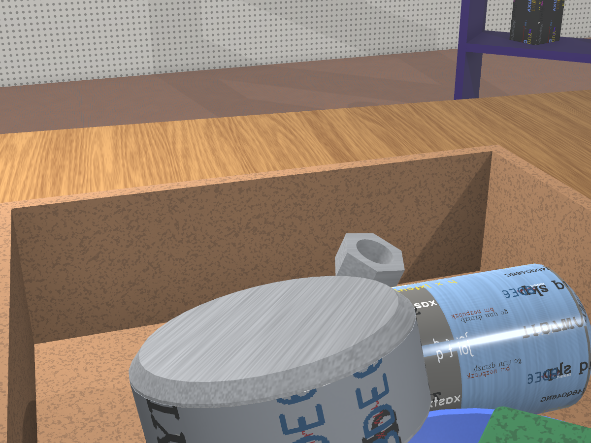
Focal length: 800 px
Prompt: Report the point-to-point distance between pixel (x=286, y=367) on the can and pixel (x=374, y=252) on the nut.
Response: roughly 15.4 centimetres

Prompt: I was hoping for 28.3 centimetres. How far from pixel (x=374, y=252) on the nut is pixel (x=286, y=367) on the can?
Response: roughly 15.4 centimetres

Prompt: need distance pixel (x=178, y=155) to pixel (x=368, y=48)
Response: roughly 333.3 centimetres

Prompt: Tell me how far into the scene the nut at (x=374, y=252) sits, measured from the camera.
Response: roughly 34.6 centimetres

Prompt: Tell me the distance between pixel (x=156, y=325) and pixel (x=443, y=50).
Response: roughly 377.5 centimetres

